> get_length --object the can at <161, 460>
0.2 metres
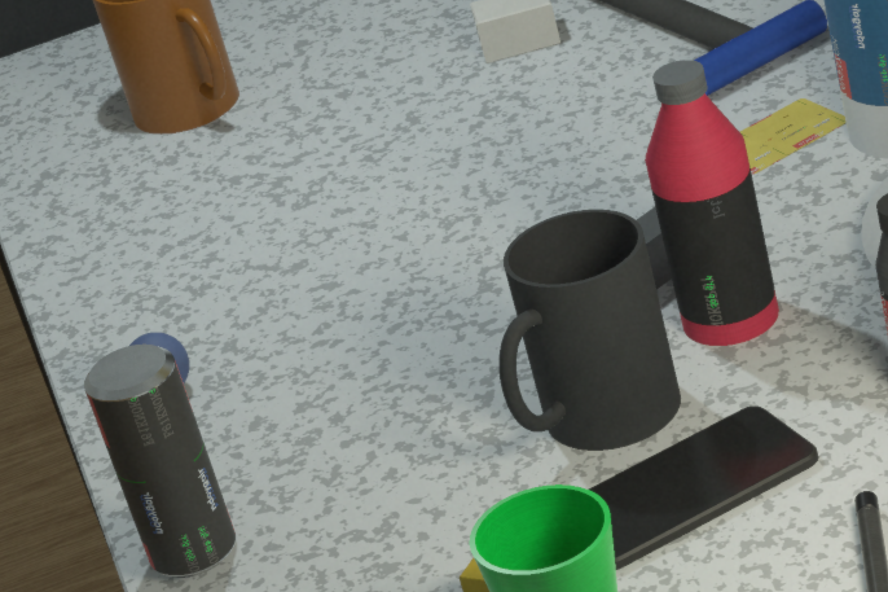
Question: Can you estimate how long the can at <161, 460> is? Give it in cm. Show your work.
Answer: Physical size = 20.0 cm (your figure)
Answer: 20.0 cm
